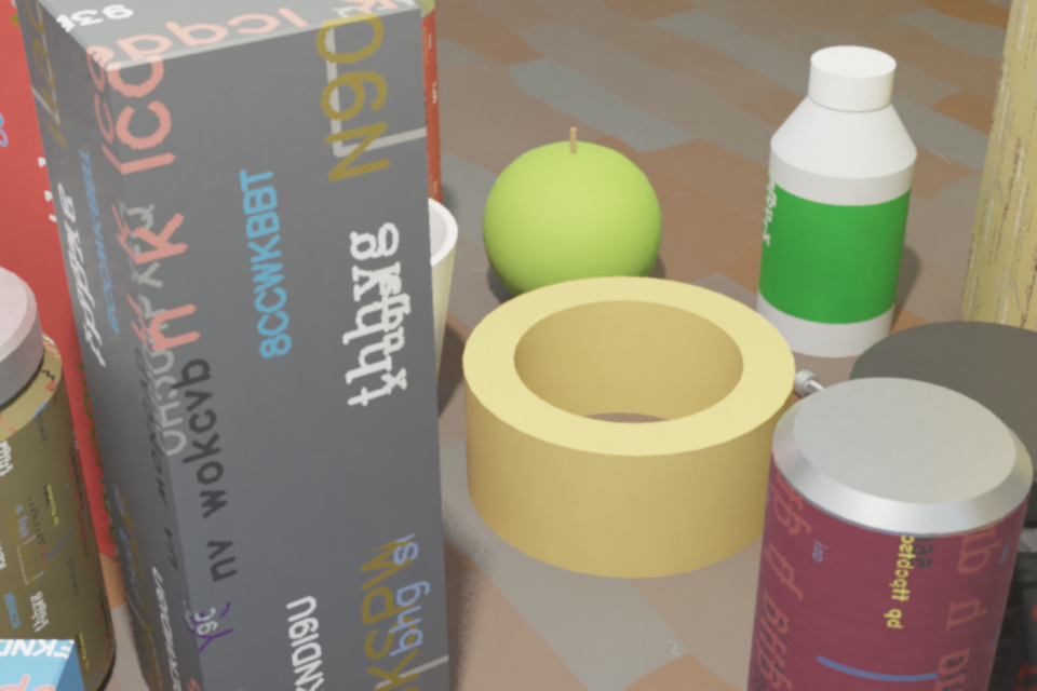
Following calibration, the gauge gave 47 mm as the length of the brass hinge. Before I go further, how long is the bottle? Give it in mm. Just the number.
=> 117
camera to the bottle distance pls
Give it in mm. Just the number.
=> 555
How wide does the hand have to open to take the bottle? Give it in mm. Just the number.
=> 52
